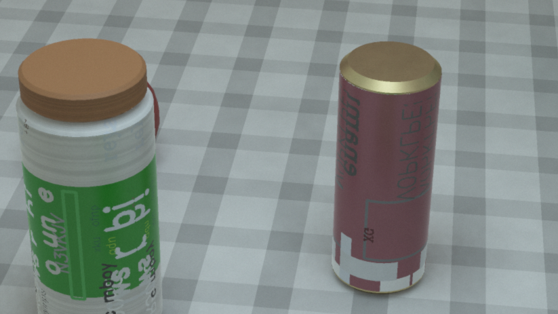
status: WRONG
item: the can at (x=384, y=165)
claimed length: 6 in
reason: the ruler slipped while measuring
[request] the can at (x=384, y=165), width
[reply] I'd put it at 2 in.
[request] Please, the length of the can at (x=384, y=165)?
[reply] My estimate is 5.5 in.
